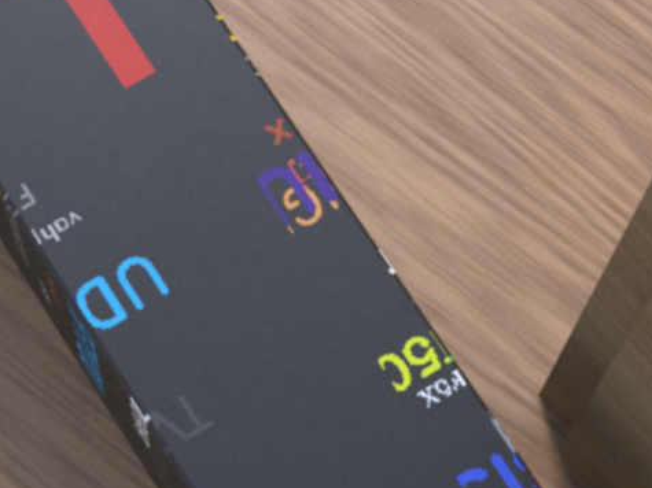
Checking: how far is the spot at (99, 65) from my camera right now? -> 12.4in.
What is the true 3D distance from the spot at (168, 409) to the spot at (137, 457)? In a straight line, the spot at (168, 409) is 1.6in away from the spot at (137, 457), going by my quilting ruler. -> 1.6in.
